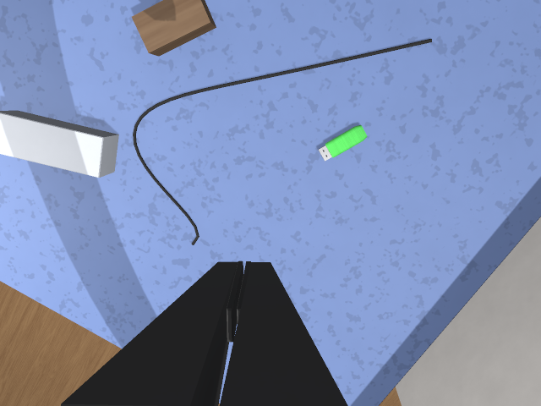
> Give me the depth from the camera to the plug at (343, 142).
~15.8 inches
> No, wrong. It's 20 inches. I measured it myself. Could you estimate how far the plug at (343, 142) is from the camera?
20 inches
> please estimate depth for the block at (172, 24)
~18.3 inches
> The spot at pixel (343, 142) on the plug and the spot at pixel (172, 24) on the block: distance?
~10.1 inches
